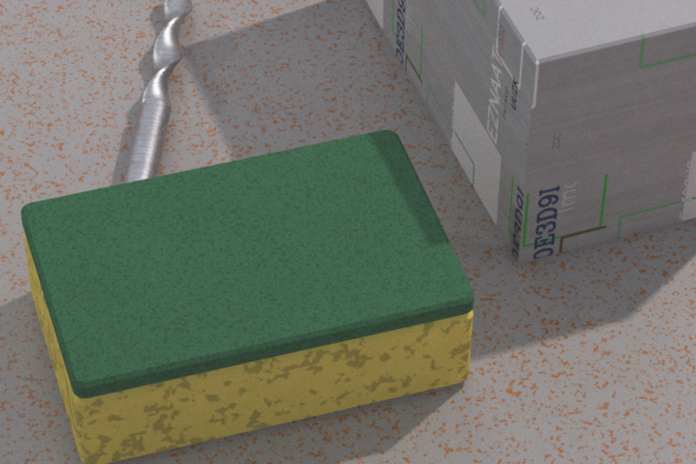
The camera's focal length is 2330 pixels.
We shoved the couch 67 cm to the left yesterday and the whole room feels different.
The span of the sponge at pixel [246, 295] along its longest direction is 10.9 cm.
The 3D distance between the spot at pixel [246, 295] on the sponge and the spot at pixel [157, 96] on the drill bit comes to 11.4 cm.
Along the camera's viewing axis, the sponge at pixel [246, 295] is 59.3 cm out.
